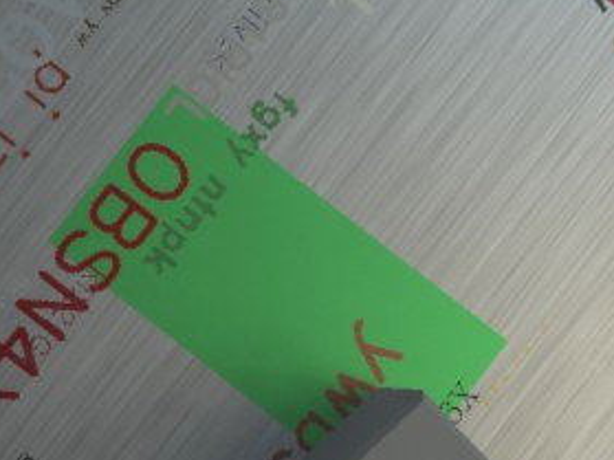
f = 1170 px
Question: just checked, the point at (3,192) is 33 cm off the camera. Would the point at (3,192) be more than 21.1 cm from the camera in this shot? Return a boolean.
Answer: True

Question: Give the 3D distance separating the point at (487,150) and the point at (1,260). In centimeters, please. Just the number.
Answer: 14.4

